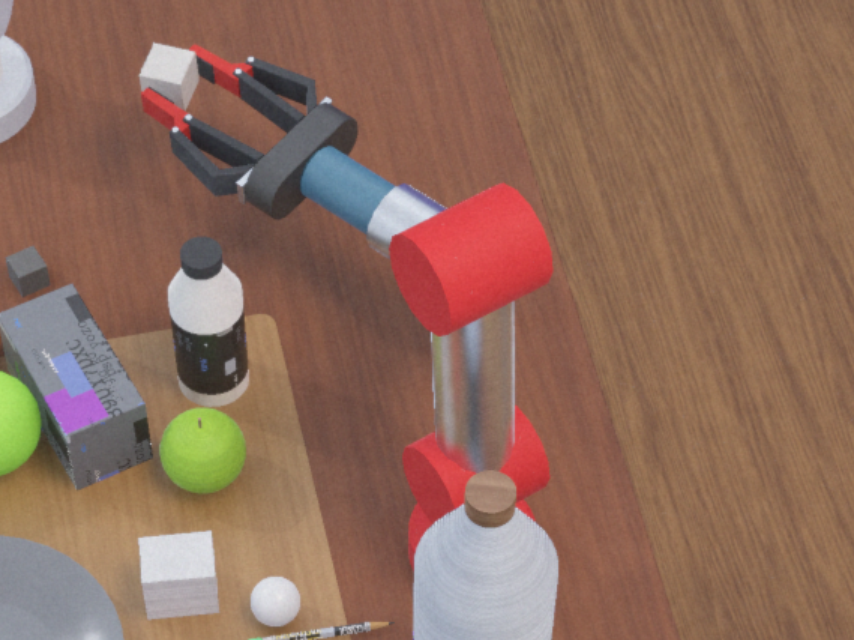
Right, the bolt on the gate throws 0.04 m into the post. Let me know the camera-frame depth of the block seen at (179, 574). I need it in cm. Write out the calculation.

True size ≈ 5.1 cm
Edge pixels: (141, 579), (214, 572)
Size in the image = √((214 - 141)² + (579 - 572)²) = 73 px
Focal length ≈ 2370 px
Depth = focal length × true size / size in the image = 2370 × 5.1 / 73 = 165.6 cm
